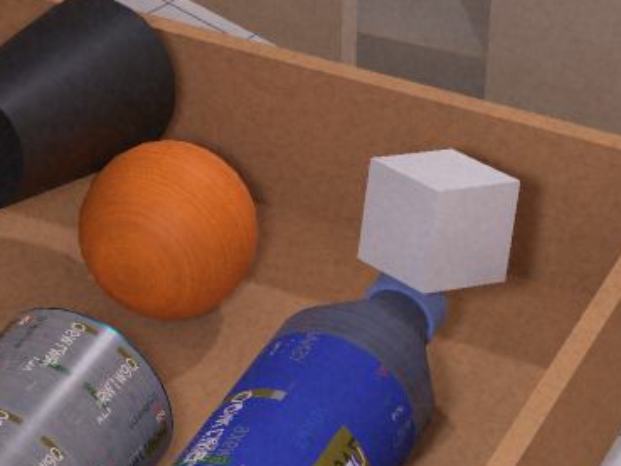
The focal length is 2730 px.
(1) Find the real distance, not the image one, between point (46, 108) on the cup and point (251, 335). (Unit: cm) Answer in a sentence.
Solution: From point (46, 108) on the cup to point (251, 335) it is 12.7 centimeters.
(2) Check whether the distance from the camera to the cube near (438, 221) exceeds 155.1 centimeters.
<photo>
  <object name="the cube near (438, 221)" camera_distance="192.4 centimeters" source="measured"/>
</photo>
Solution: yes
